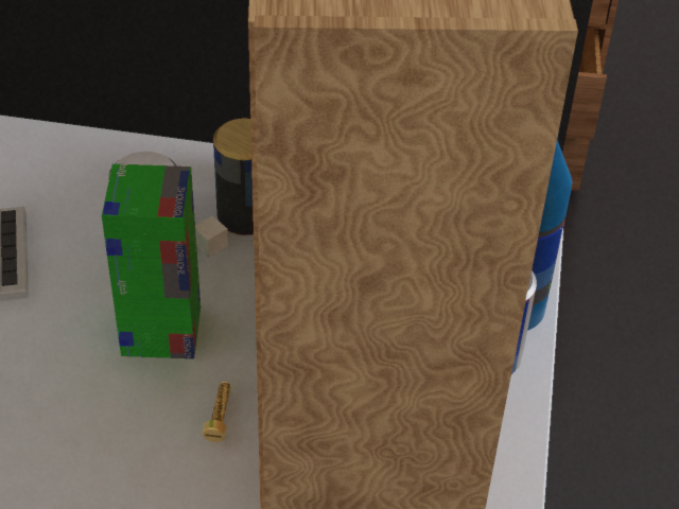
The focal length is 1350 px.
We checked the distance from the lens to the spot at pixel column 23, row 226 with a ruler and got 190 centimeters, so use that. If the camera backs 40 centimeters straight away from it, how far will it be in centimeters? 230 centimeters
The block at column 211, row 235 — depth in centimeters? 187.3 centimeters
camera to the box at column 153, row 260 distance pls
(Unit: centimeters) 162.9 centimeters
